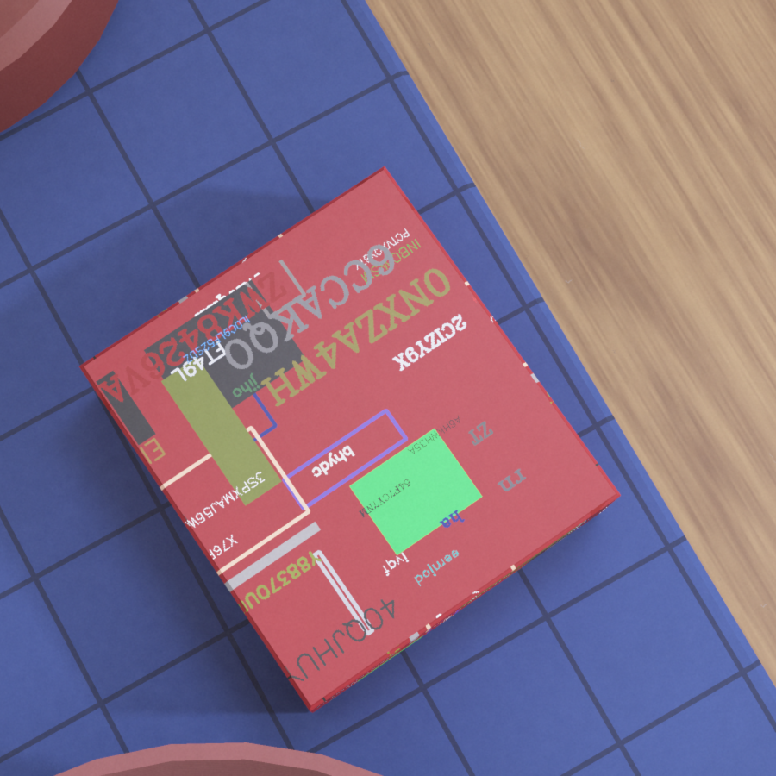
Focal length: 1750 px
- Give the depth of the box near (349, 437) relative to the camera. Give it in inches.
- about 13.4 inches
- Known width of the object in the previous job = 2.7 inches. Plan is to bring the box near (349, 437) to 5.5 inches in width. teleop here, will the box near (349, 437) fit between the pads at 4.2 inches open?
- yes
